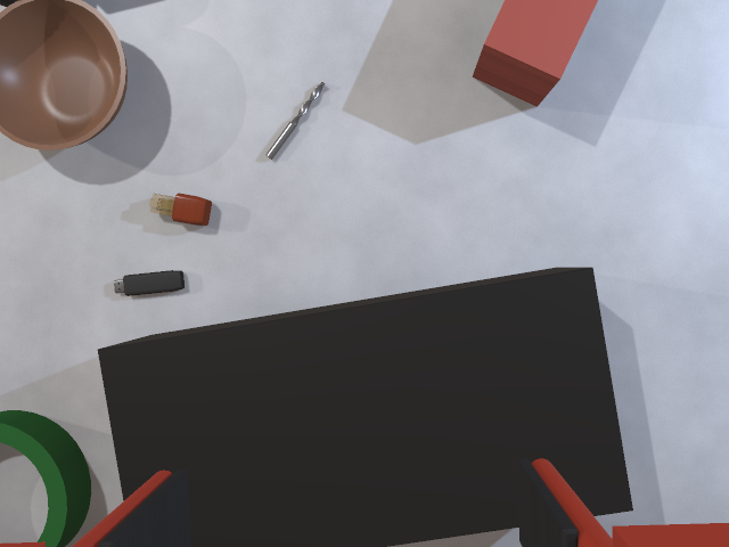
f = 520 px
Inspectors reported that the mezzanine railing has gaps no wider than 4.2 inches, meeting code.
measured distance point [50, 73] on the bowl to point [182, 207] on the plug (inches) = 4.8
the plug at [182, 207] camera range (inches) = 12.5
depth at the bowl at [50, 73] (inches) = 13
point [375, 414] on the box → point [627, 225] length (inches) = 7.5
